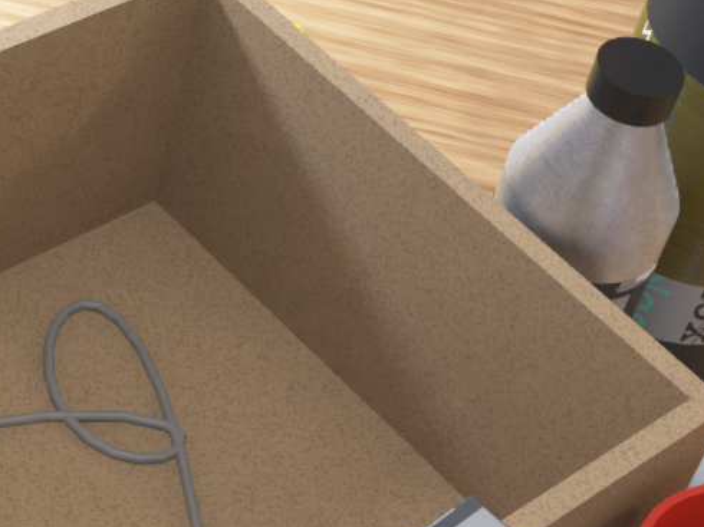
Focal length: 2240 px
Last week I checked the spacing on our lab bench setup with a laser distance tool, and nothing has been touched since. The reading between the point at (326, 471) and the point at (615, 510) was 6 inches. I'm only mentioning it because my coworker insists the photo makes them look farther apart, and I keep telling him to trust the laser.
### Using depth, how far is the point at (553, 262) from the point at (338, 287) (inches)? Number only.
5

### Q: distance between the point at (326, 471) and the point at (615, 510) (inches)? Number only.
6

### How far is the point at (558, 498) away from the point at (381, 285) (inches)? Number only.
7

